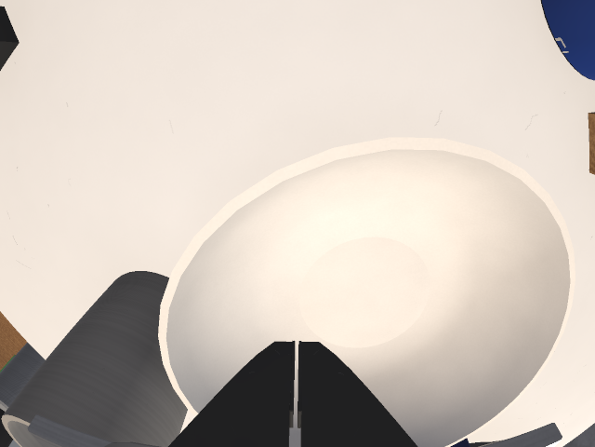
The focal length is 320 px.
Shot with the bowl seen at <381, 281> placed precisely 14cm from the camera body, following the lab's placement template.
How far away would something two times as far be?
28cm.
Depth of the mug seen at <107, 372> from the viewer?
About 8.5cm.
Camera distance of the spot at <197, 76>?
About 11.2cm.
